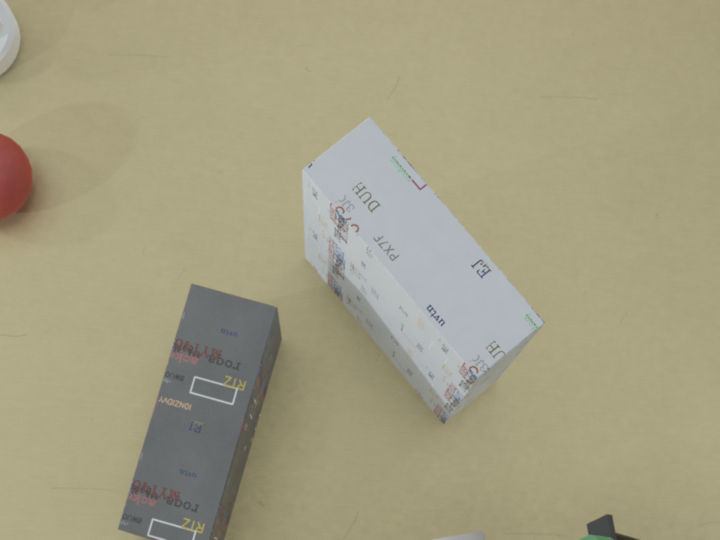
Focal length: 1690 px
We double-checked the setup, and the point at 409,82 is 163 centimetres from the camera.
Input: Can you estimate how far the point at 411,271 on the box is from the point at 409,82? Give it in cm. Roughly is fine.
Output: 42 centimetres
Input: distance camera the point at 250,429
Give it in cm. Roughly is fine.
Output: 149 centimetres
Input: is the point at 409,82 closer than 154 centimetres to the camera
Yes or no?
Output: No
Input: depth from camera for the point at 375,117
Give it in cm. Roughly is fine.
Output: 162 centimetres
